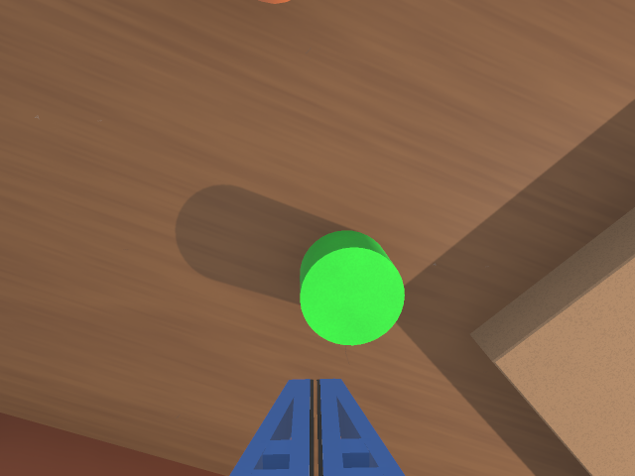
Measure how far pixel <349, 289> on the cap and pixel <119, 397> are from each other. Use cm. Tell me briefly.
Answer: roughly 13.8 cm
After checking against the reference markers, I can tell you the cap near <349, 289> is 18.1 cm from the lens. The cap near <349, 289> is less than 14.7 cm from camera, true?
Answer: no
